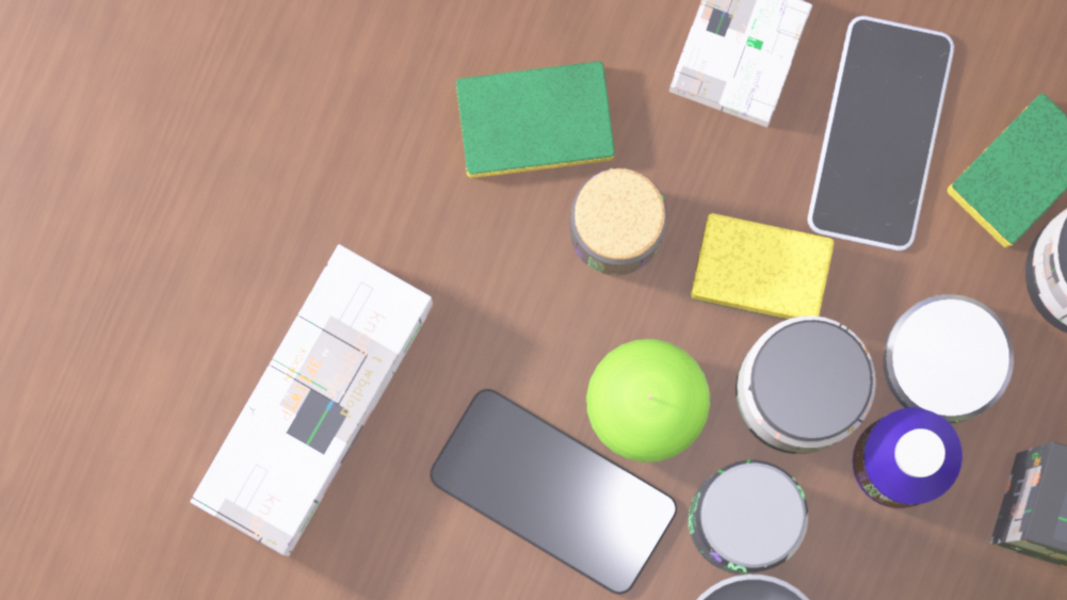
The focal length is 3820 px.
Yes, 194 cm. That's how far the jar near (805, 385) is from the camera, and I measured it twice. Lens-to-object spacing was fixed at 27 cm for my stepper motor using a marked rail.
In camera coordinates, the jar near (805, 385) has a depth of 194 cm.
